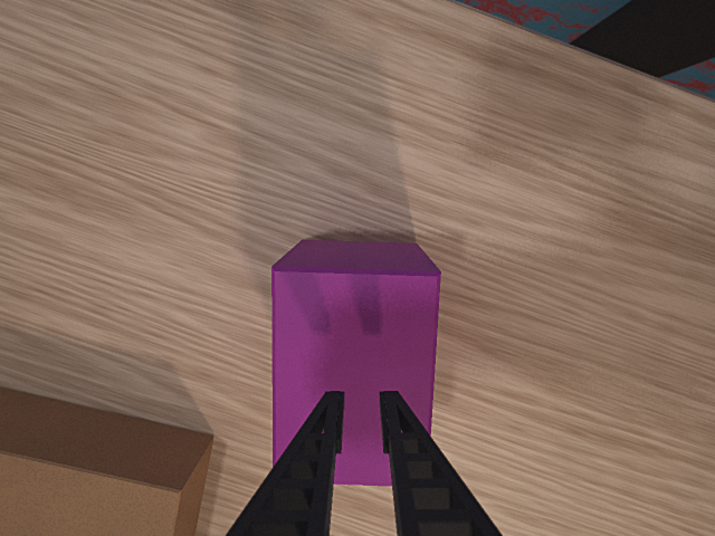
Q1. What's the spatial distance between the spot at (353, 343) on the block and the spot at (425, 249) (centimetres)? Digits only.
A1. 7.8

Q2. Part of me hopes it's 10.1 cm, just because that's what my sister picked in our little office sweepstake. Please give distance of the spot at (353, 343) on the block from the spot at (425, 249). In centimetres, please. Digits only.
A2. 7.8

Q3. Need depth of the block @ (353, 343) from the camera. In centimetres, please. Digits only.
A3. 14

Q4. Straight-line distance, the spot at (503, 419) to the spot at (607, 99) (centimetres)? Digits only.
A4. 15

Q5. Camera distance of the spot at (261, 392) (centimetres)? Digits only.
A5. 21.8

